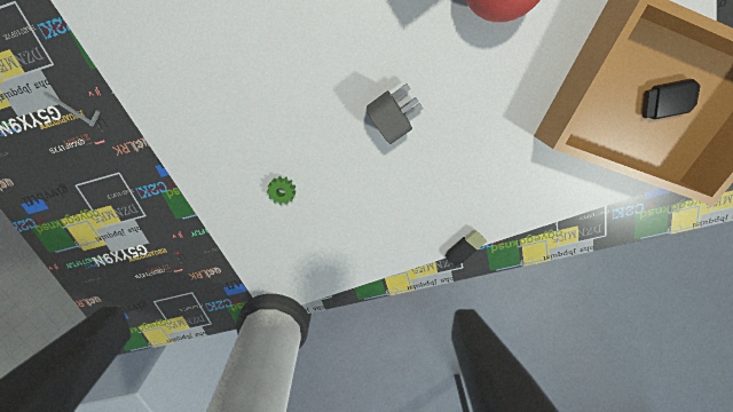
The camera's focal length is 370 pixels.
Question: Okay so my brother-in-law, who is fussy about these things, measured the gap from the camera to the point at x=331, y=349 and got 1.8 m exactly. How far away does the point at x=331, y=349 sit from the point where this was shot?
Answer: 1.8 m, as you mentioned.

